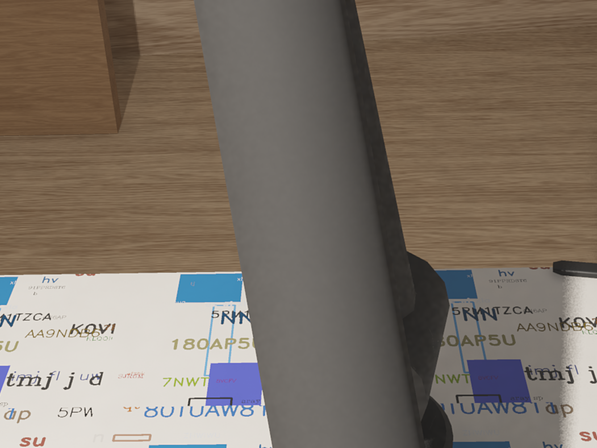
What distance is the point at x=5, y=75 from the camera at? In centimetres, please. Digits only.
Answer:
267
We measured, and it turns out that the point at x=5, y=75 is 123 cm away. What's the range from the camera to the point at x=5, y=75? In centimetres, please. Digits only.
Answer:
123
